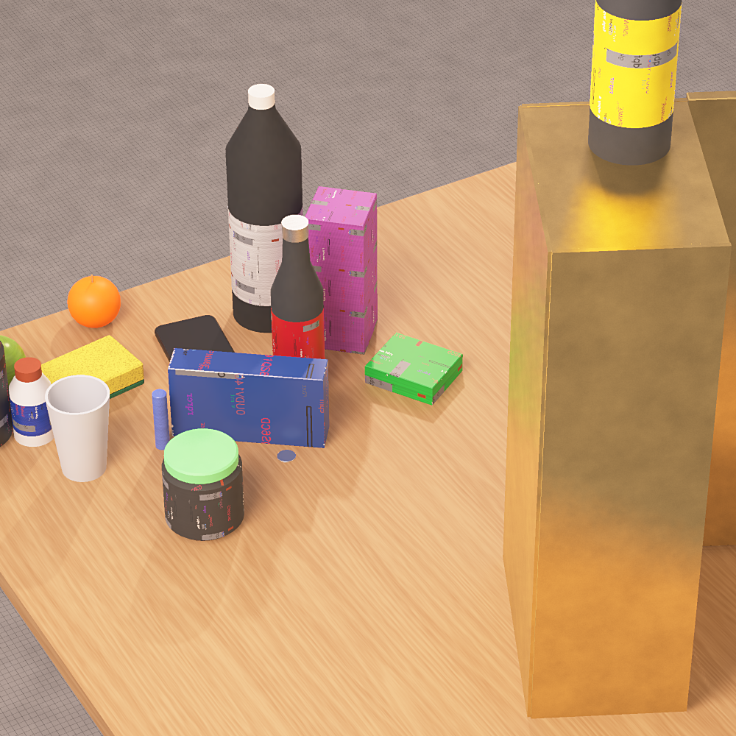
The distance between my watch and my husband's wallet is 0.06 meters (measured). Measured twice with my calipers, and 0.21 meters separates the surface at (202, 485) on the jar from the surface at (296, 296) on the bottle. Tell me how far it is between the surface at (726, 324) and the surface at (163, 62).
2.17 meters
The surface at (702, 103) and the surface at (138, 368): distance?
0.65 meters
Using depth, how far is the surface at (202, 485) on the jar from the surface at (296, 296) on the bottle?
0.21 meters
